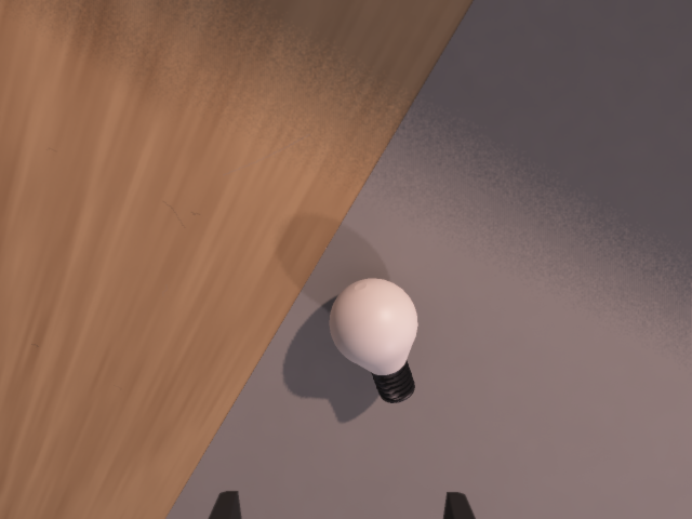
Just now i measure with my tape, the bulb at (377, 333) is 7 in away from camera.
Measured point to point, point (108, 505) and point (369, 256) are 8 in apart.
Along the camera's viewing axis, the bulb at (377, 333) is 7 in out.
